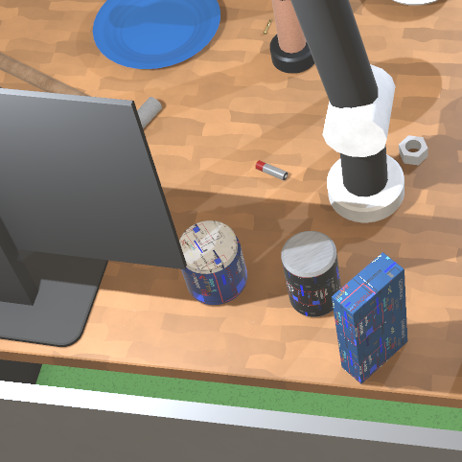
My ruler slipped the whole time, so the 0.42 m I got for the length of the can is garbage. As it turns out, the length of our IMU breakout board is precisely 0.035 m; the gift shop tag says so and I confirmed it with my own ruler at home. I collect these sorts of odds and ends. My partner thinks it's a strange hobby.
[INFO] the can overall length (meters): 0.12
